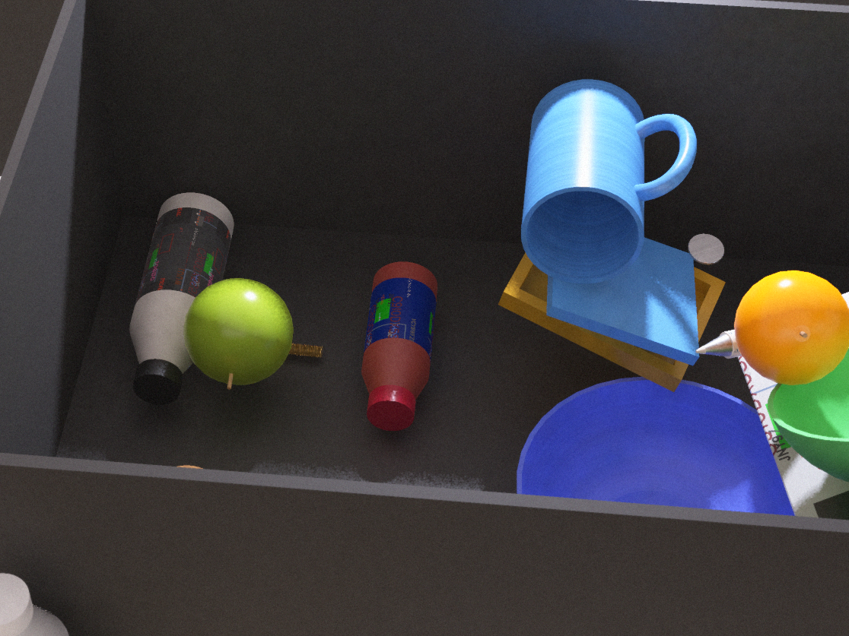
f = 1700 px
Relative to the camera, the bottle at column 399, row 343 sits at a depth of 1.084 m.
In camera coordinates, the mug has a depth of 0.992 m.
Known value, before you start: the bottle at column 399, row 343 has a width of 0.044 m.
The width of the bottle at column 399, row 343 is 0.044 m.
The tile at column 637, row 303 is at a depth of 1.073 m.
